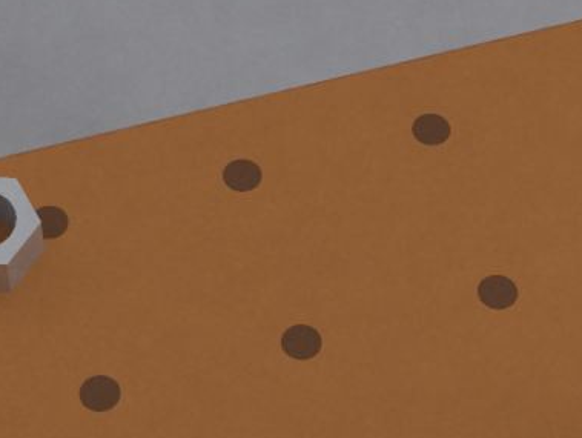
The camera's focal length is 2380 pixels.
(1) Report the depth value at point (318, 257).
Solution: Estimated at 17.9 inches.
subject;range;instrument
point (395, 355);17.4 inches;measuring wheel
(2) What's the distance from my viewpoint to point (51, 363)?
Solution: It's 17.3 inches away.
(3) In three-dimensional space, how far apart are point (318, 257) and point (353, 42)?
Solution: Straight line: 45.1 inches.
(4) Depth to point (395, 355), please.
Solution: The depth is 17.4 inches.
